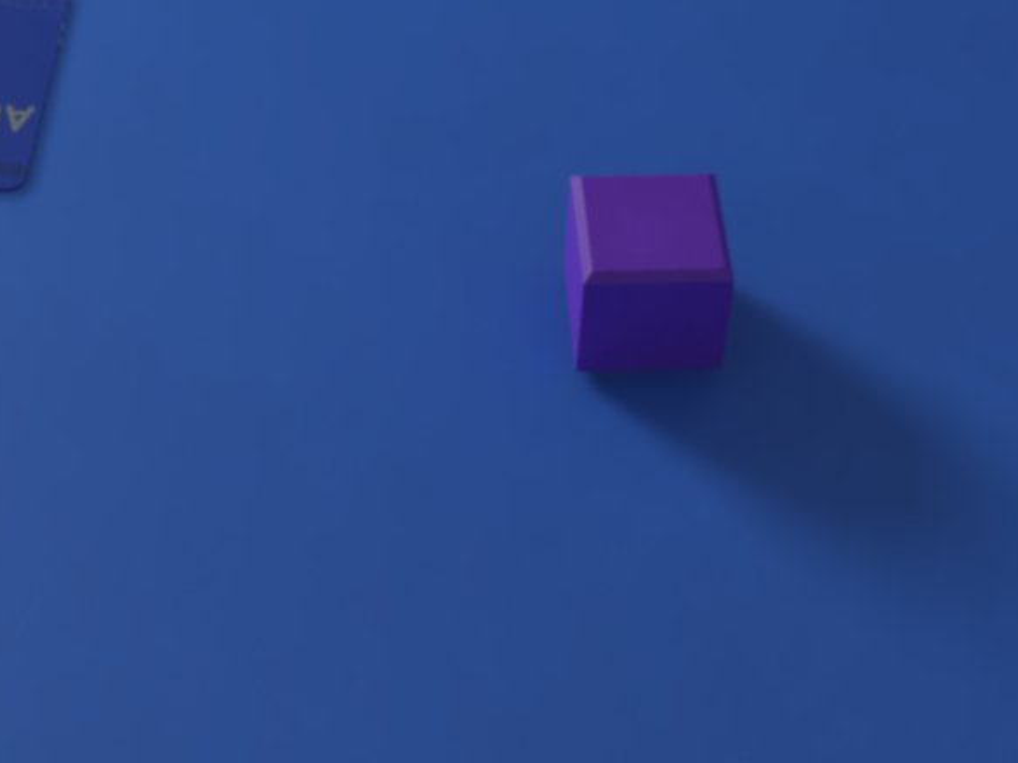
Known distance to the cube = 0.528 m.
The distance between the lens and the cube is 0.528 m.
